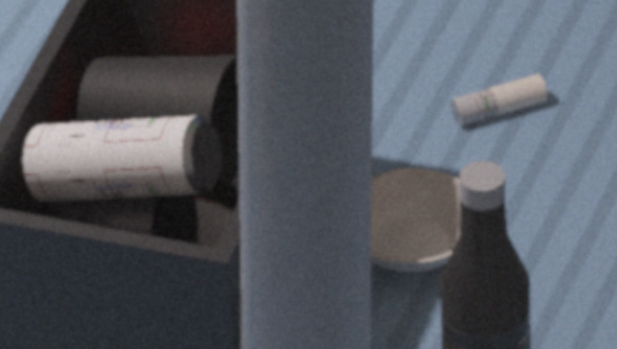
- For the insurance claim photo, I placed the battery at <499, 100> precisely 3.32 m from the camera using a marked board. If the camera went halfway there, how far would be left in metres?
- 1.66 m
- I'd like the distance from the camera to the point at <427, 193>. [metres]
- 3.25 m
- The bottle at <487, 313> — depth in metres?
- 2.97 m
